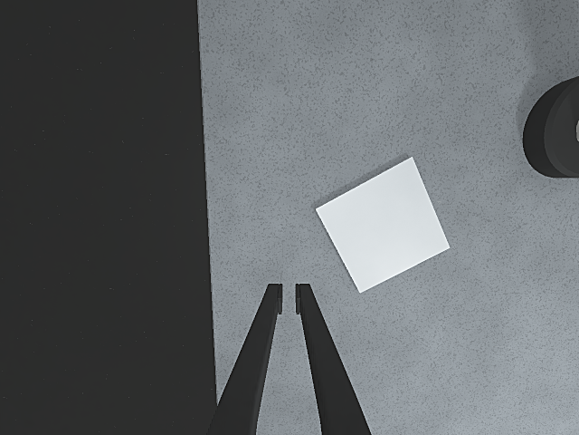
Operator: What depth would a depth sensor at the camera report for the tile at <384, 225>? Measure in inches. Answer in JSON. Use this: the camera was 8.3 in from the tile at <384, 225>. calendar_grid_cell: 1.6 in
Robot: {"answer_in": 8.3}
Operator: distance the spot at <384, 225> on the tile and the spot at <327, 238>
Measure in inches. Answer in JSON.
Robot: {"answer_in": 2.2}
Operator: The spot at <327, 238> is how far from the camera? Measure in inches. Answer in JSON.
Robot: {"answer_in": 8.5}
